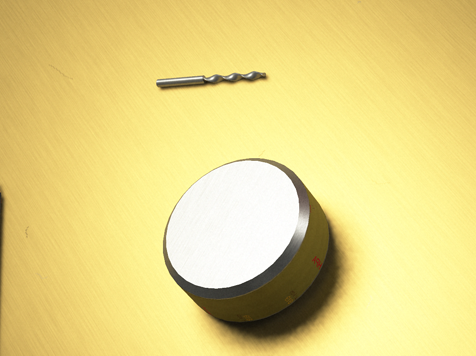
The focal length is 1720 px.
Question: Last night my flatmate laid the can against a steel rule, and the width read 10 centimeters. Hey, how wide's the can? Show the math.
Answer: Physical span = 10.0 cm, as given
So the width is 10.0 cm.
